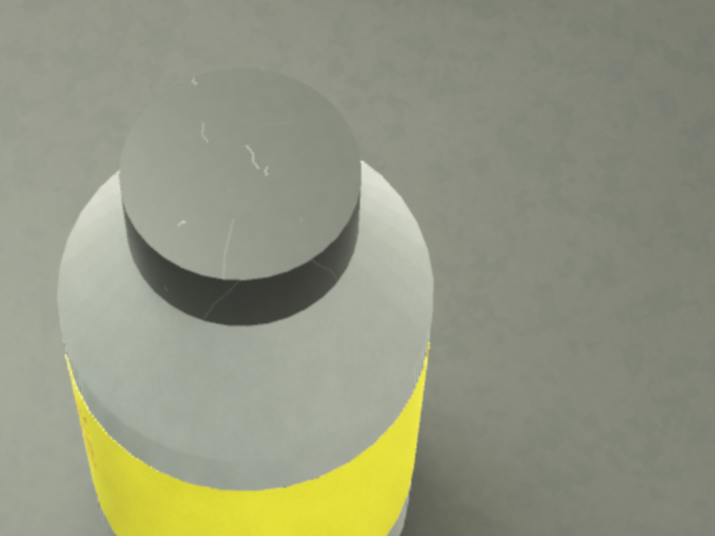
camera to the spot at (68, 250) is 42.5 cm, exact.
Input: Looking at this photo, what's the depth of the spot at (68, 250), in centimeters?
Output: 42.5 cm
